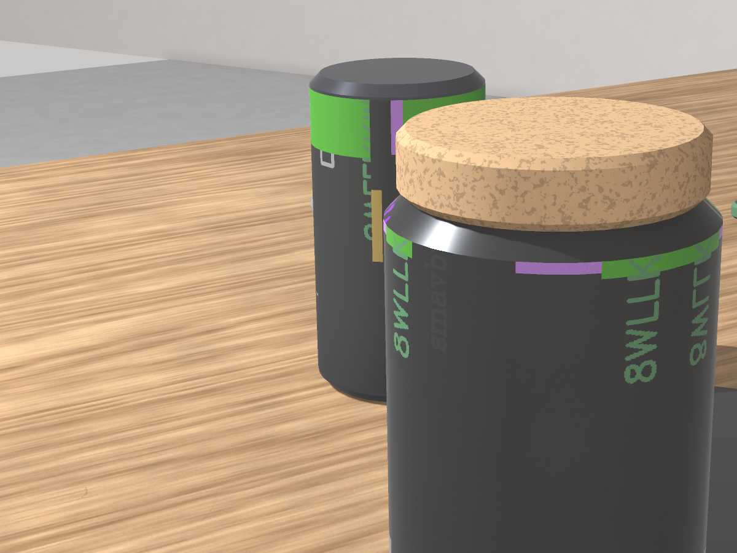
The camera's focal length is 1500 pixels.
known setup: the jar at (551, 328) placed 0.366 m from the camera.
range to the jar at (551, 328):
0.366 m.
